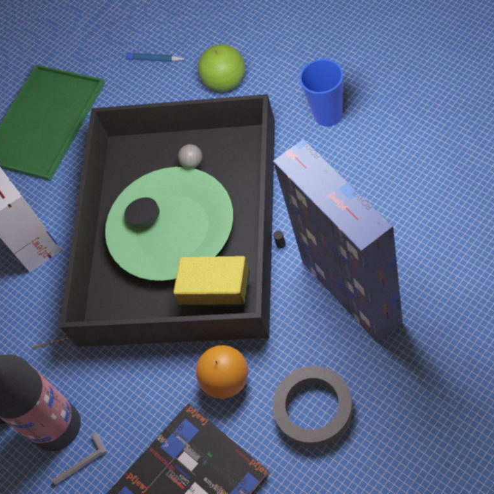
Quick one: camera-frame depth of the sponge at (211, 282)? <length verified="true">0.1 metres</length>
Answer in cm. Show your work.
True span: about 10.0 cm, as given
Edge pixels: (175, 282), (247, 281)
Span in pixels = sqrt((247 - 175)^2 + (282 - 281)^2) = 72 px
Focal length: about 930 px
Depth = focal length * true span / span in pixels = 930 * 10.0 / 72 = 129.2 cm
